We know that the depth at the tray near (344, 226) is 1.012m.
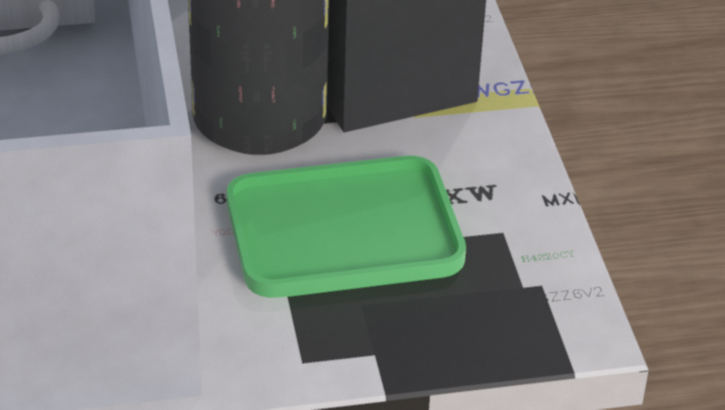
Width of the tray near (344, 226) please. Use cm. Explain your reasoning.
Distance from the camera = 101.2 cm (as stated)
Edges: (235, 238), (453, 211)
Apparent span = sqrt((453 - 235)^2 + (238 - 211)^2) = 220 px
Focal length ≈ 1860 px
True span = distance from the camera * apparent span / focal length = 101.2 * 220 / 1860 = 12.0 cm
